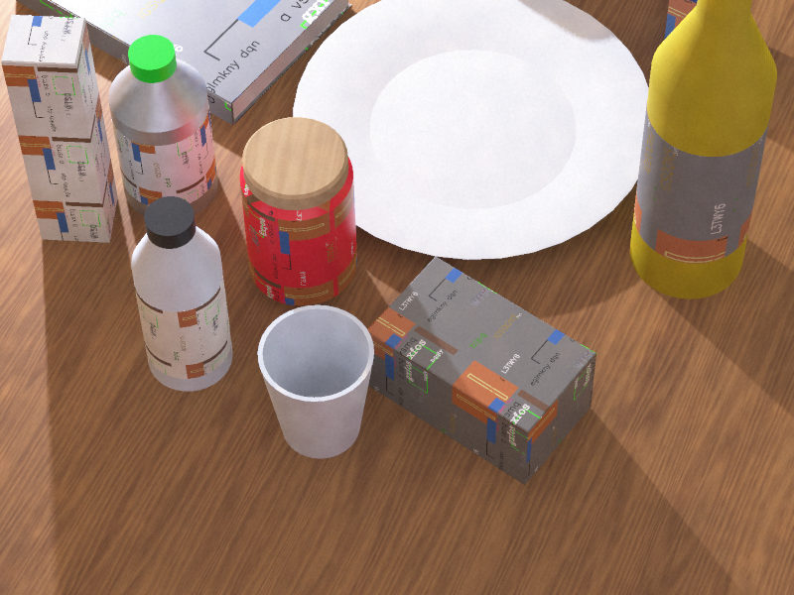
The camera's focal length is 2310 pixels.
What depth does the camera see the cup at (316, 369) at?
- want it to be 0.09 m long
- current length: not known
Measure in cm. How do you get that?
True size ≈ 9.7 cm
Edge pixels: (296, 450), (325, 305)
Apparent size = √((325 - 296)² + (450 - 305)²) = 148 px
Depth = focal length · true size / apparent size = 2310 · 9.7 / 148 = 151.4 cm
